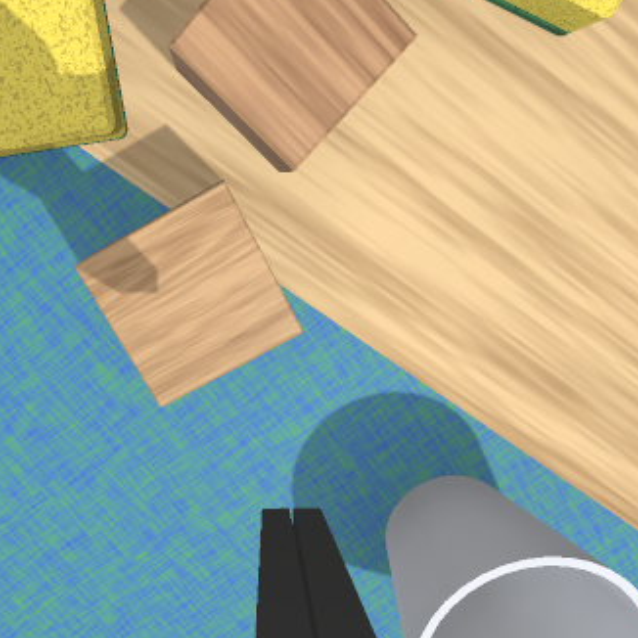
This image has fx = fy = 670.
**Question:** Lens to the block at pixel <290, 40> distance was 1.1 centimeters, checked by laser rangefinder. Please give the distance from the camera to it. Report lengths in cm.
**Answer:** I think there's been a mix-up: it looks like 19.6 centimeters, not 1.1 centimeters.

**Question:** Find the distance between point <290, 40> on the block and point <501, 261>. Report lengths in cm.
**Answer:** 12.2 centimeters

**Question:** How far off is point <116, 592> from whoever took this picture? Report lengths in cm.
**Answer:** 27.6 centimeters

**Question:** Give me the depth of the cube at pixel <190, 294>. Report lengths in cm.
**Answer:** 20.4 centimeters

